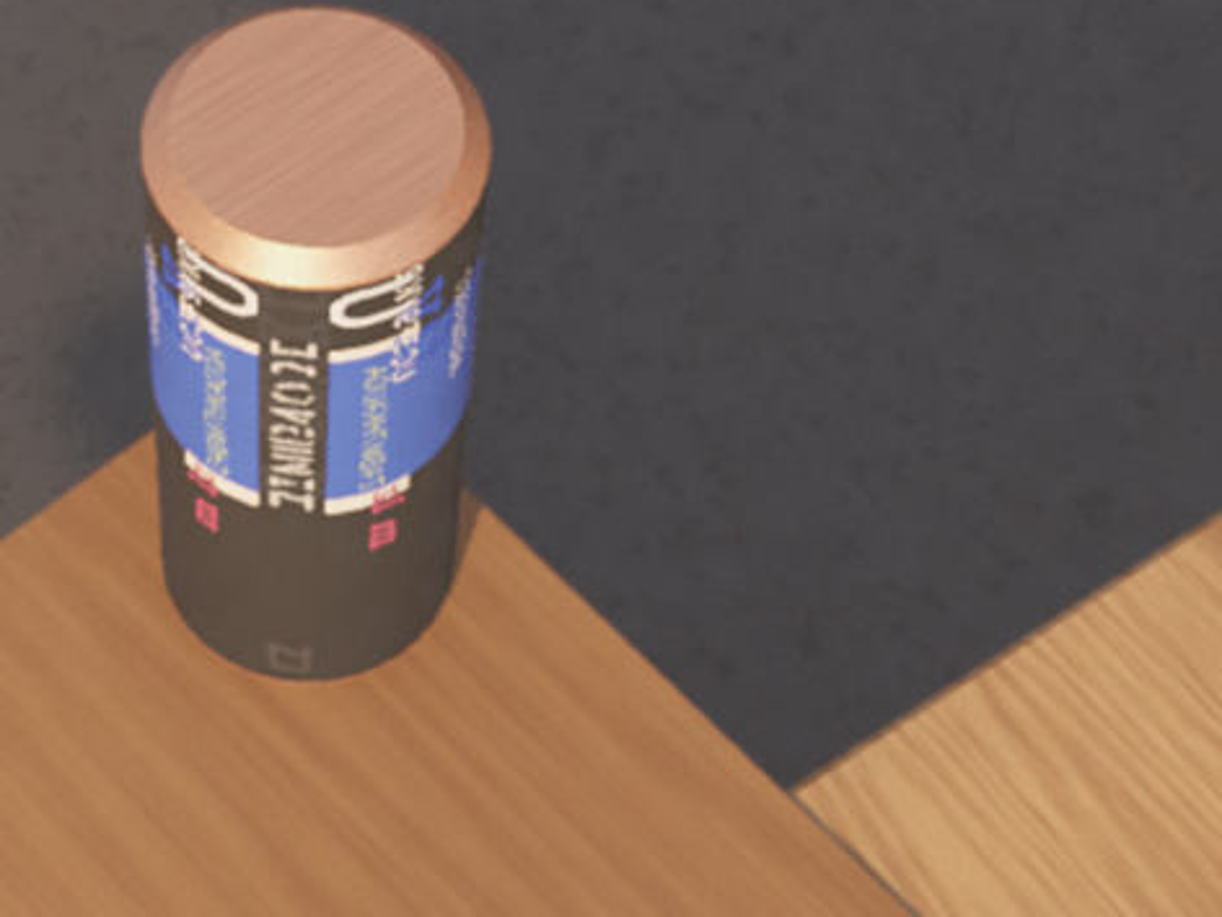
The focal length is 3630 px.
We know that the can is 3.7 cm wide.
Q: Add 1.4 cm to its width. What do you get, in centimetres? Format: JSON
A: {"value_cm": 5.1}
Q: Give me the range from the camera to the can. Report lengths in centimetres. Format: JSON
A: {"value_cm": 39.7}
